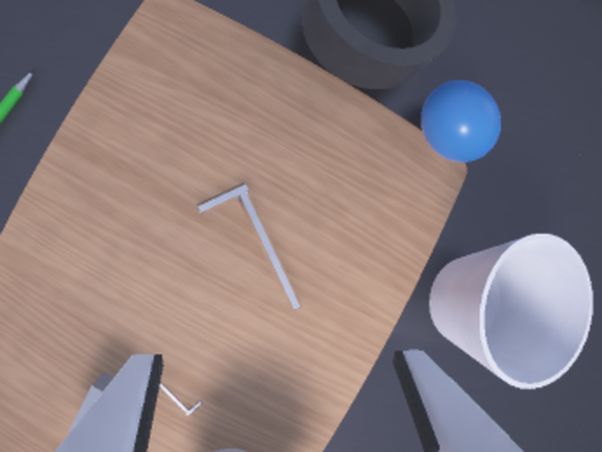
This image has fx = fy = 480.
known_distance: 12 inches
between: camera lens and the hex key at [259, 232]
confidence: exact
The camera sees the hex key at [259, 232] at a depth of 12 inches.
